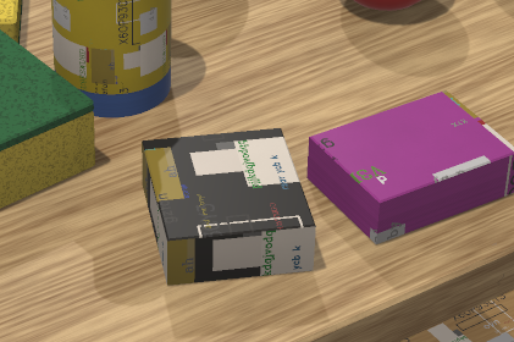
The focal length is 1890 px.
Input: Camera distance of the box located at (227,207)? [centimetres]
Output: around 89.5 centimetres
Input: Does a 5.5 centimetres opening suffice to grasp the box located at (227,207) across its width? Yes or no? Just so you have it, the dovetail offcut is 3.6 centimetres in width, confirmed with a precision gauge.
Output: no
